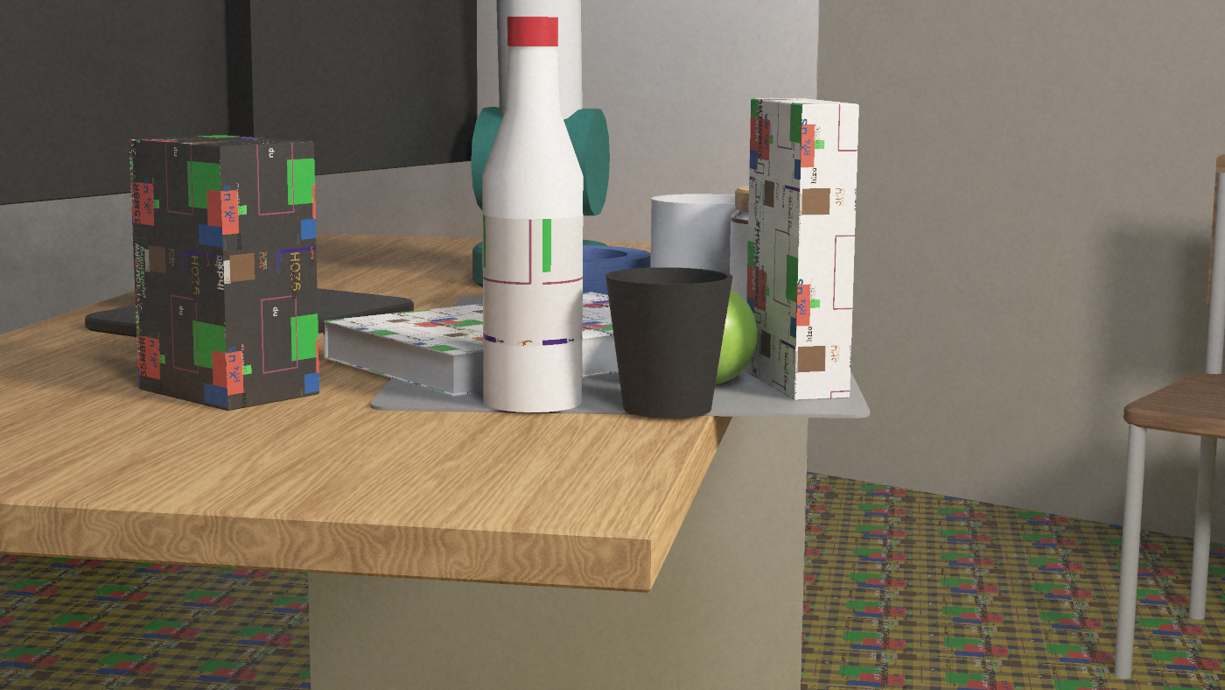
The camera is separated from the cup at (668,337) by 101.4cm.
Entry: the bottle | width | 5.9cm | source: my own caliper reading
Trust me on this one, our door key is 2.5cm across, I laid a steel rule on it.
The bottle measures 5.9cm across.
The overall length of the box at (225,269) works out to 16.5cm.
